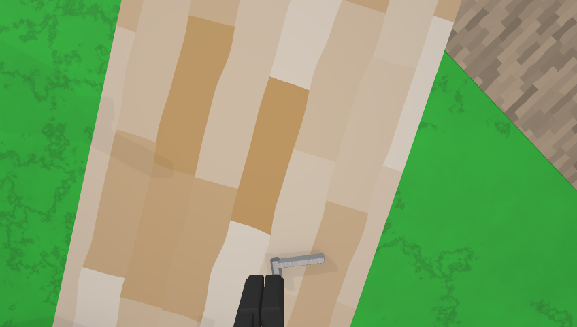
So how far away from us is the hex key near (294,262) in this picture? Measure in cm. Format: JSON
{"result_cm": 22.3}
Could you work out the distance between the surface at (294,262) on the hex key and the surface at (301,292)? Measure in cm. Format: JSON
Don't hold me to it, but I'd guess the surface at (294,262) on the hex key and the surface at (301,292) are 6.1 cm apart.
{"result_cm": 3.4}
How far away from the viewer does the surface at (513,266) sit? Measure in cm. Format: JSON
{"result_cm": 22.9}
